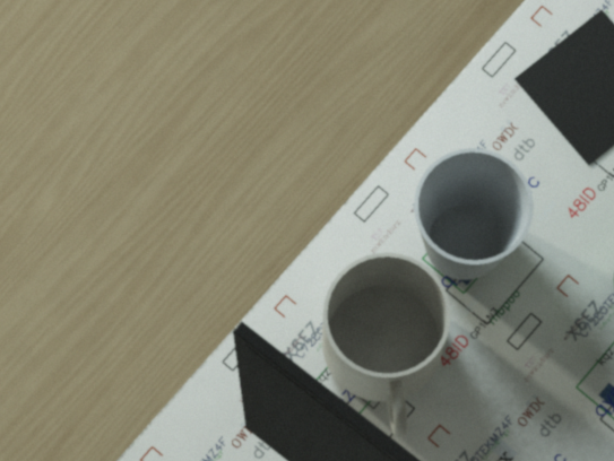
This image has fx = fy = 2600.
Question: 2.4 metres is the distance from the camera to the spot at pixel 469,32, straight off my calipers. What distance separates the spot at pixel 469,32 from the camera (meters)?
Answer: 2.4

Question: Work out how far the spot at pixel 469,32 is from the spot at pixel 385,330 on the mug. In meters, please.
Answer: 0.83

